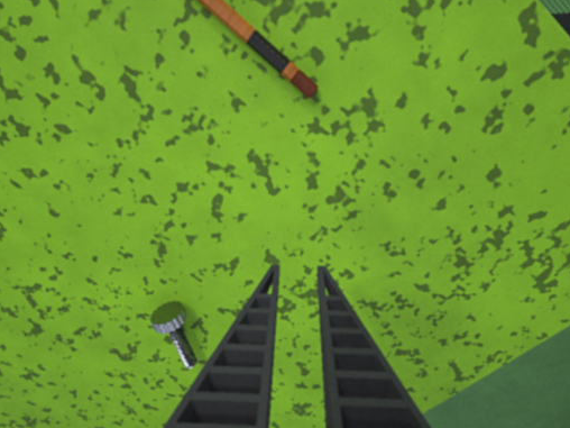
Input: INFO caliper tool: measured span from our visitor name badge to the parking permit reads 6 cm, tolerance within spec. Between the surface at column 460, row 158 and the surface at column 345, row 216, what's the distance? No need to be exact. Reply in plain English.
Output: About 7 cm apart.
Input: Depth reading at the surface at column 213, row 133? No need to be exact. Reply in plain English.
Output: About 20 cm.
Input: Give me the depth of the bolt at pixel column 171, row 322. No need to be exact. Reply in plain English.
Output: Roughly 24 cm.
